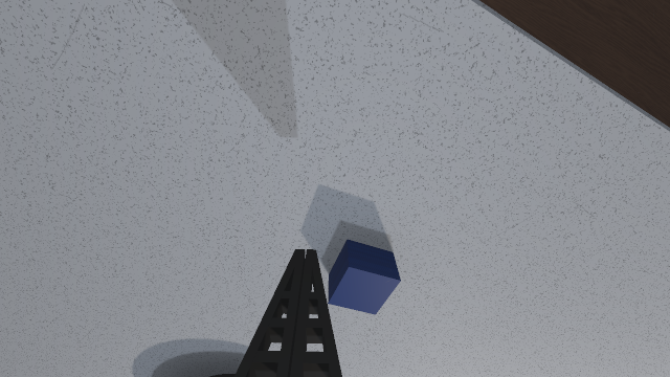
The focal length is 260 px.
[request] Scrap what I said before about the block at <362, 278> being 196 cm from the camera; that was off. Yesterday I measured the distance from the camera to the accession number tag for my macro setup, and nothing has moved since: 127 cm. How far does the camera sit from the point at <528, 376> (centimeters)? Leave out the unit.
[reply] 28
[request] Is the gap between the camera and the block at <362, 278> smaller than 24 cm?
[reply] yes
